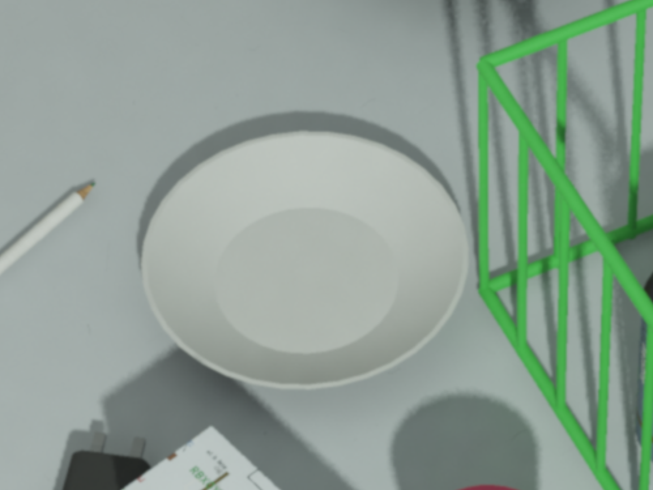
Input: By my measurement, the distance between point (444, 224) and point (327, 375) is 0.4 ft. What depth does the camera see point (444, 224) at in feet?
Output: 6.7 ft
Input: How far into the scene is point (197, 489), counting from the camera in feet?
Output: 6.1 ft
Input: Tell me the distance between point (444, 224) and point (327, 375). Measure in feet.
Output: 0.4 ft
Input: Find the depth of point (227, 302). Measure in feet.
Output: 6.7 ft
